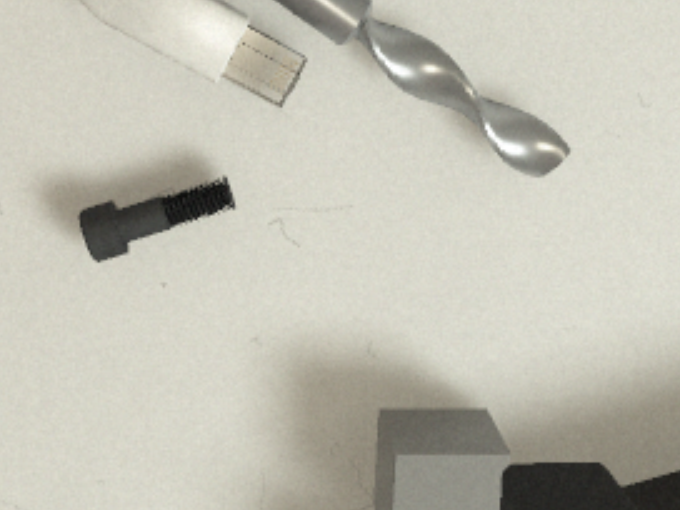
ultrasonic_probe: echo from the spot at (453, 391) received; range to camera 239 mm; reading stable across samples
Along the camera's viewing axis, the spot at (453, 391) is 239 mm out.
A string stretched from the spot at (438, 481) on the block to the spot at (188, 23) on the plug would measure 87 mm.
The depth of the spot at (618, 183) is 231 mm.
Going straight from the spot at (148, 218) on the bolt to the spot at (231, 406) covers 41 mm.
